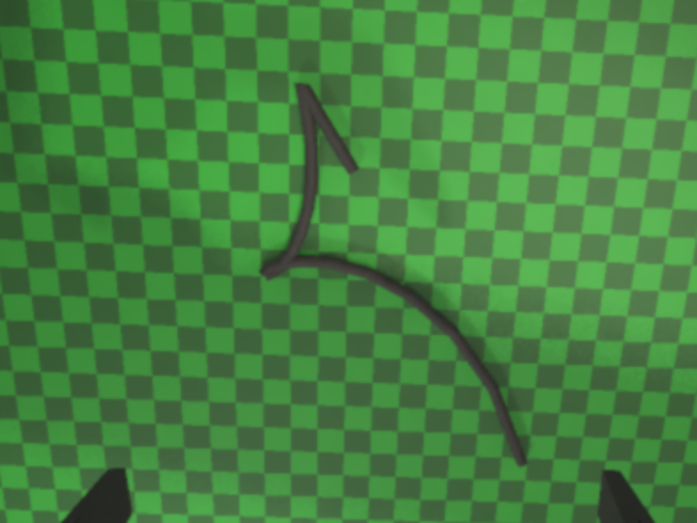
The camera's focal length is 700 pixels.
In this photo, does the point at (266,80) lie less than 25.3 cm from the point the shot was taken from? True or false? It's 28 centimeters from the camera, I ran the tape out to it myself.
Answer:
False.
